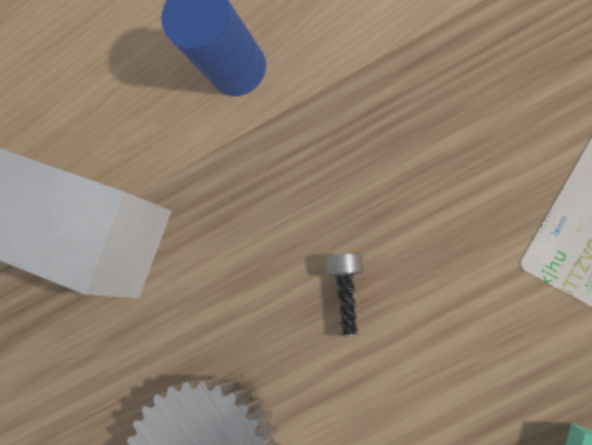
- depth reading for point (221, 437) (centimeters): 23
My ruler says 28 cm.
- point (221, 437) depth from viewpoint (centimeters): 28
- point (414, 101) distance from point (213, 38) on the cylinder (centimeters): 10.5
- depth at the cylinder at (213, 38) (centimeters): 27.2
